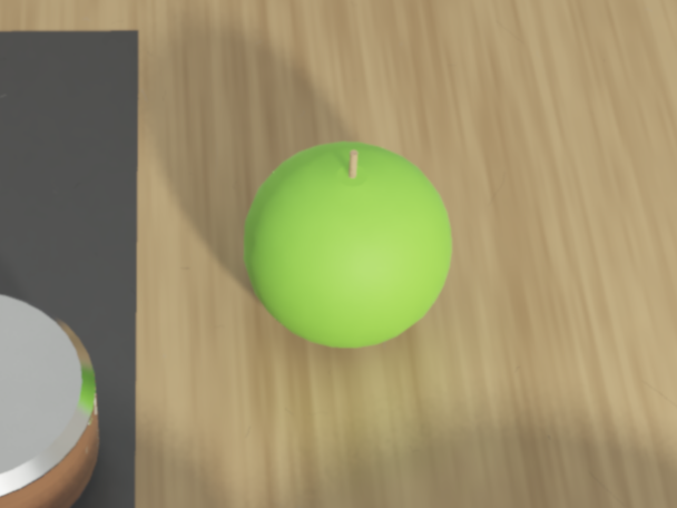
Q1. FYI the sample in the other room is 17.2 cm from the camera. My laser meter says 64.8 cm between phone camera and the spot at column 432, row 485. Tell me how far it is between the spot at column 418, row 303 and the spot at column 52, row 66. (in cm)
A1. 19.9 centimeters

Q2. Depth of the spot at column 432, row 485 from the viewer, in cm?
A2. 64.8 centimeters

